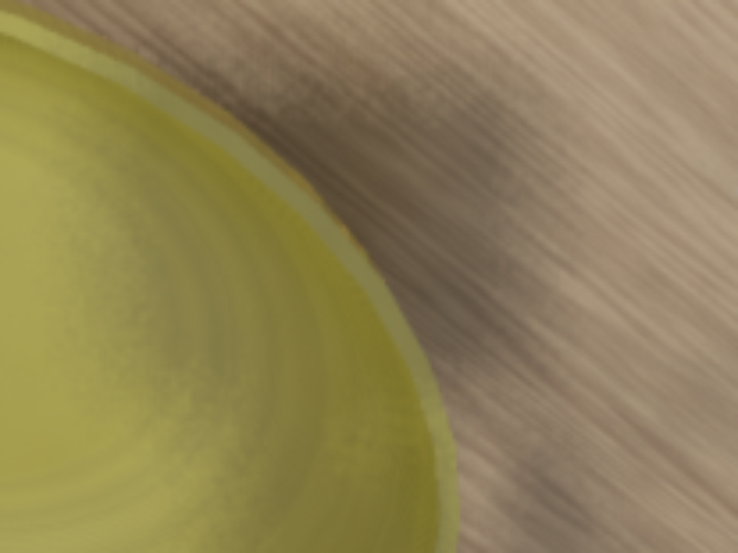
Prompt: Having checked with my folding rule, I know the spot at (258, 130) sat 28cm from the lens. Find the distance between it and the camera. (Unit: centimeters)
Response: 28cm

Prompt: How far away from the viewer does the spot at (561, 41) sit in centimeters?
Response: 26.6cm

